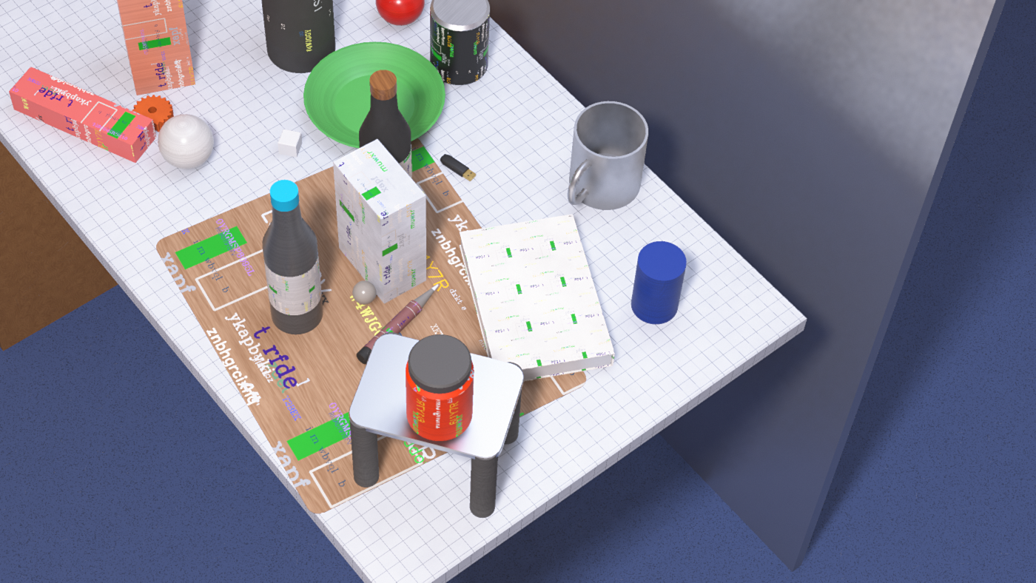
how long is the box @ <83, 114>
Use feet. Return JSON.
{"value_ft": 0.6}
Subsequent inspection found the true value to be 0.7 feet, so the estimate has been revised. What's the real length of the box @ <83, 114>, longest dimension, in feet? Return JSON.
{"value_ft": 0.7}
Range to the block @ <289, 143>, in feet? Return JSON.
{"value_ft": 8.5}
